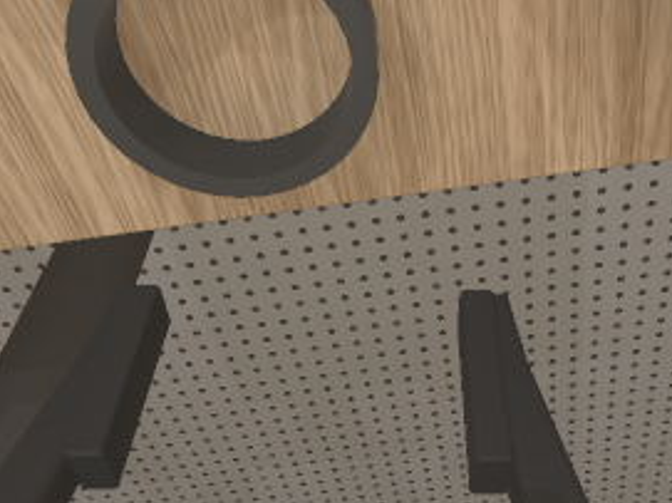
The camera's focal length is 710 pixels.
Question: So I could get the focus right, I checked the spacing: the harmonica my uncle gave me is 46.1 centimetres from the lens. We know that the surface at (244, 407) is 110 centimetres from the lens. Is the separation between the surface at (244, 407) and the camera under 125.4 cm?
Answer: yes

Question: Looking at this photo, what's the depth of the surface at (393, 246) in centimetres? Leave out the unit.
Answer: 88.3

